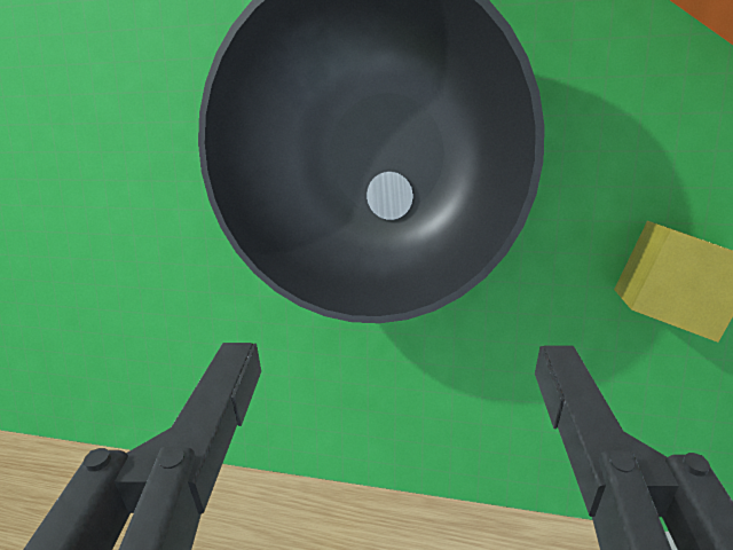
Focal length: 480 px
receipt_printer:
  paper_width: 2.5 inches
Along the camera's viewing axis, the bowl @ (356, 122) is 9 inches out.
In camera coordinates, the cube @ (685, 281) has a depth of 7 inches.
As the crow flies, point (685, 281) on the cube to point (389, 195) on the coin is 5 inches.
